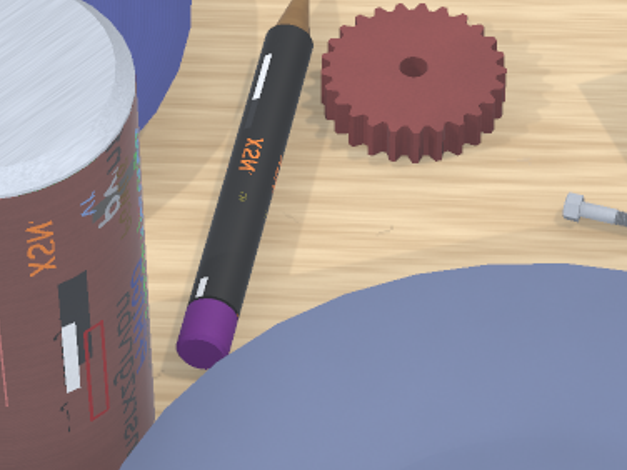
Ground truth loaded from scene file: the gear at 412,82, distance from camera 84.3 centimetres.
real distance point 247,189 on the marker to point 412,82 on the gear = 5.8 centimetres
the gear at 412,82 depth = 84.3 centimetres
